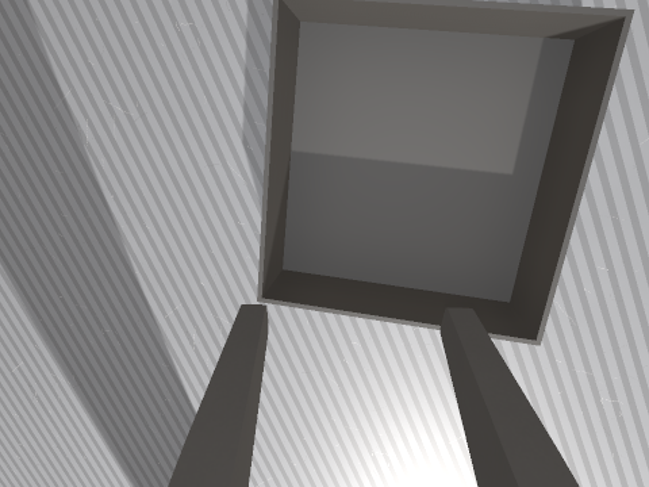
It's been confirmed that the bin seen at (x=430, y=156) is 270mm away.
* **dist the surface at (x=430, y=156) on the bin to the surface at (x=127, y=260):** 246mm
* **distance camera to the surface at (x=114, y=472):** 394mm
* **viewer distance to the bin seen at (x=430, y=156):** 270mm
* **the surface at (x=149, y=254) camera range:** 324mm
